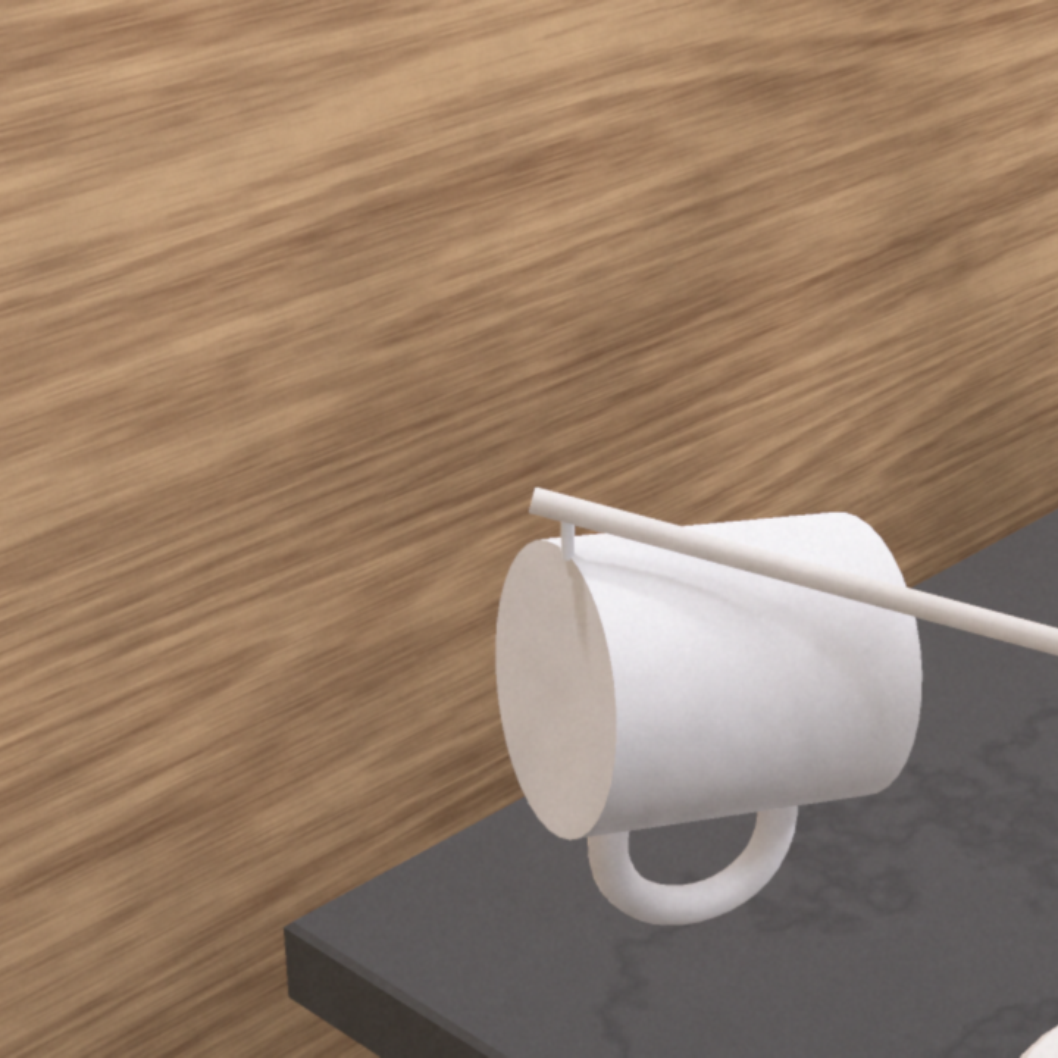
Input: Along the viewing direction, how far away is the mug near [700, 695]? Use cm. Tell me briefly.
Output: Somewhere near 62.2 centimetres.
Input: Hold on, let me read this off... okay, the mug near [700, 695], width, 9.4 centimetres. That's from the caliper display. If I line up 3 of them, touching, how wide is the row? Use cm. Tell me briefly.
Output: Going by the figure you gave, it's 28.2 centimetres.
